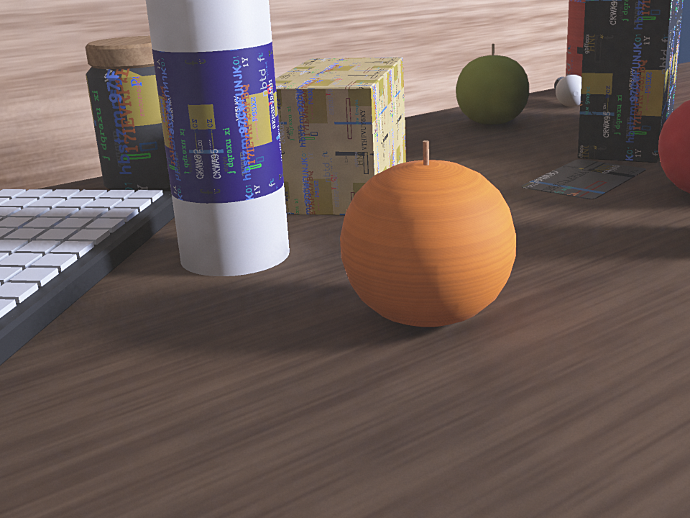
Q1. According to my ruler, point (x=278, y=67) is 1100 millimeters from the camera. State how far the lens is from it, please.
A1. 1100 millimeters

